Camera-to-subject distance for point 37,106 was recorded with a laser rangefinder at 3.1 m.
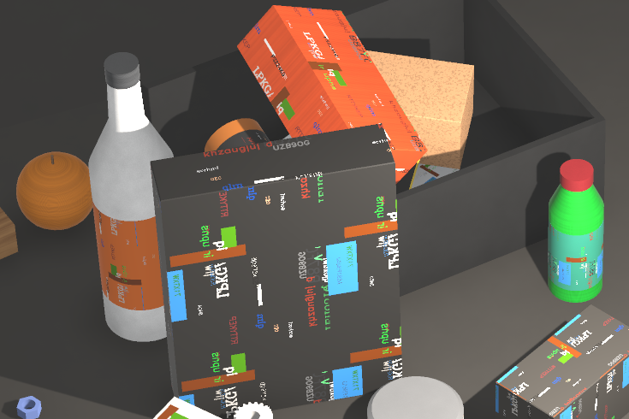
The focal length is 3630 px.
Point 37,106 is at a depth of 3.1 m.
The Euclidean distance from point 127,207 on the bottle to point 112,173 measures 0.03 m.
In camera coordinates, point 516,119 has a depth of 2.84 m.
